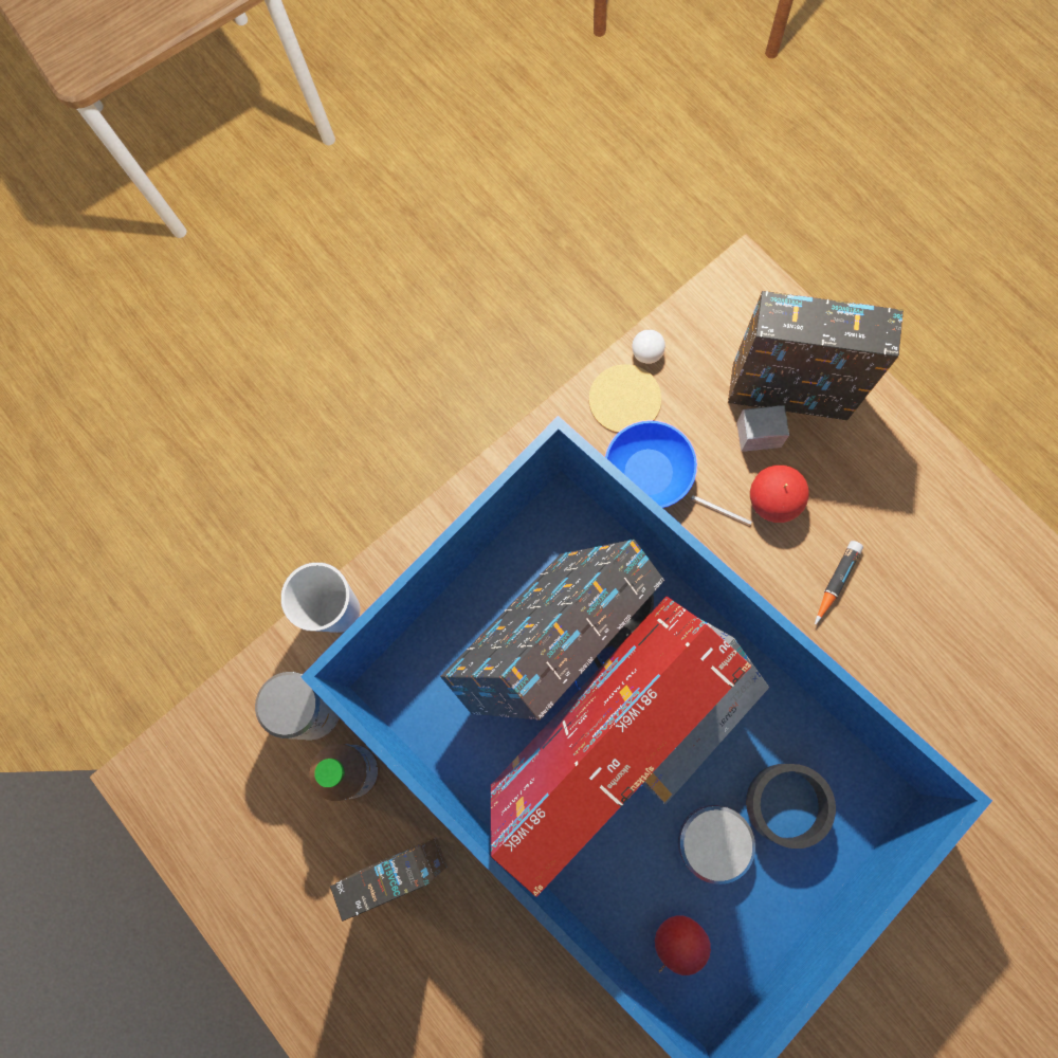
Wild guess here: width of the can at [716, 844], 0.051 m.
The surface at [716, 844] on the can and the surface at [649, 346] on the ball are 0.609 m apart.
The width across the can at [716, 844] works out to 0.087 m.
